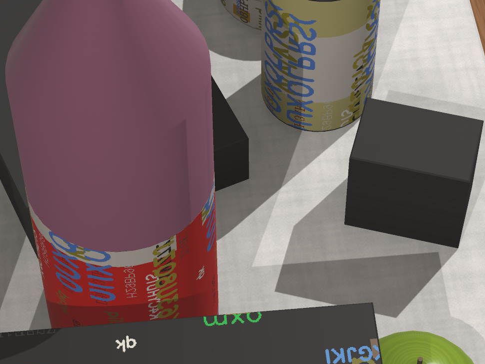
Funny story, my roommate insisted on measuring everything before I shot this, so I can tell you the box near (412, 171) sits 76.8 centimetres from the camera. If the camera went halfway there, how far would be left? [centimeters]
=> 38.4 centimetres
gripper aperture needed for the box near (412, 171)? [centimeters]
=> 5.6 centimetres
